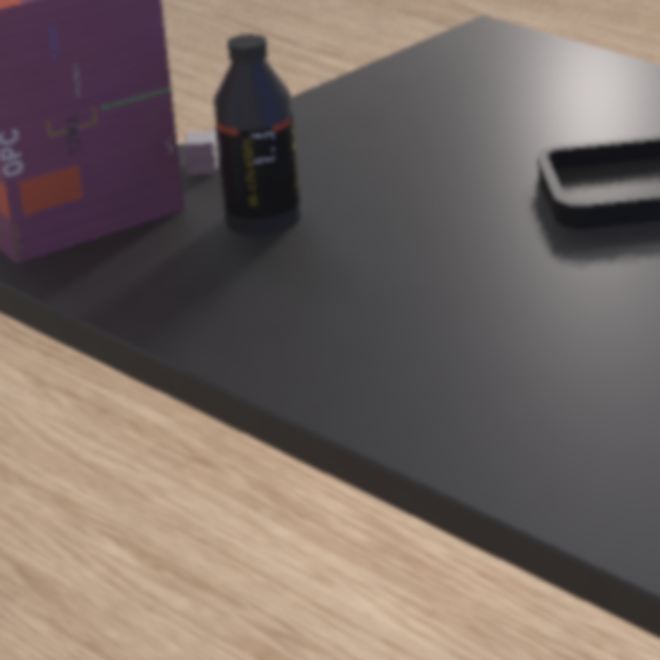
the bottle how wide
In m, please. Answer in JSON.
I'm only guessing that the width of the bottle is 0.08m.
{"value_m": 0.06}
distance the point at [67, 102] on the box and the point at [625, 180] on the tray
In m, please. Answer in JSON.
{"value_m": 0.44}
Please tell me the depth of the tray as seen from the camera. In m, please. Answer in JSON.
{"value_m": 1.63}
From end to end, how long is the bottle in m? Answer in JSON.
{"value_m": 0.16}
